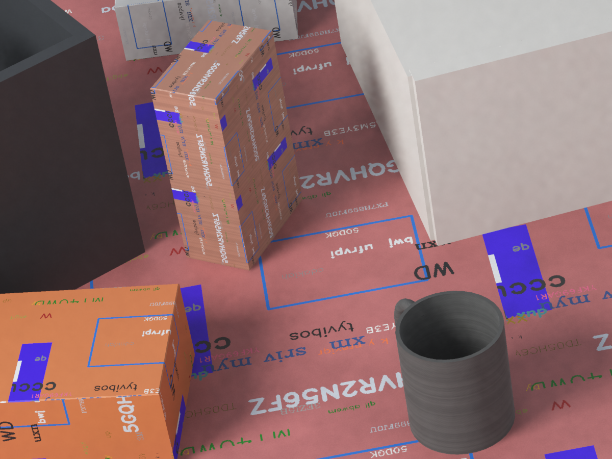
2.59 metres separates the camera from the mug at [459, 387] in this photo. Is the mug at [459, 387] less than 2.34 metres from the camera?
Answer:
no
